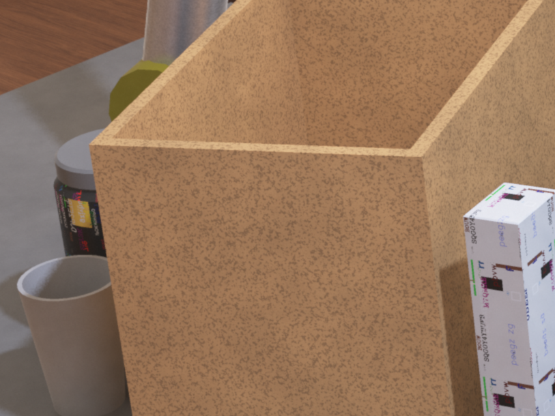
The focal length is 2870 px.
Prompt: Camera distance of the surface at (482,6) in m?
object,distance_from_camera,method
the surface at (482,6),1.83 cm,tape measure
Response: It looks closer to 1.83 metres, so I'd double-check that 1.83 cm.

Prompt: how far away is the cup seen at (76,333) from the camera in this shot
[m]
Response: approx. 1.77 metres

